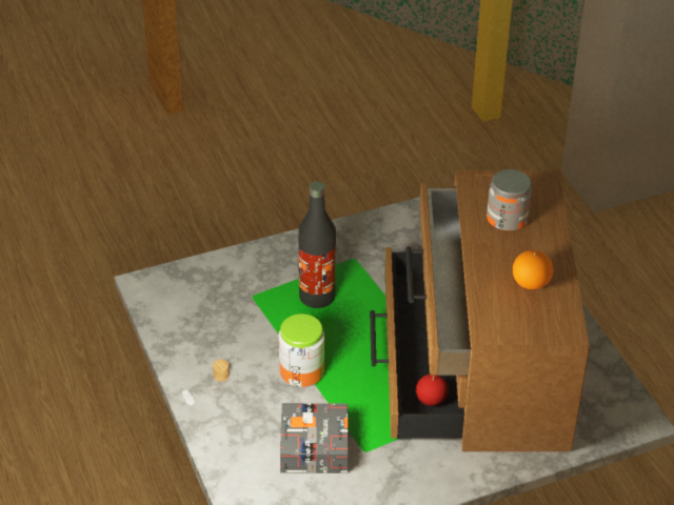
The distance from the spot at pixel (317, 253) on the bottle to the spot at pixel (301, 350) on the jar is 0.23 meters.
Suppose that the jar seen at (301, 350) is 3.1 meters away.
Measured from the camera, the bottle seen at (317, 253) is 3.24 meters away.
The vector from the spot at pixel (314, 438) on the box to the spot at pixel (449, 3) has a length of 3 meters.
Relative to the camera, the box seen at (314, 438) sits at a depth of 3 meters.
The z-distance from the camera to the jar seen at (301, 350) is 3.1 meters.
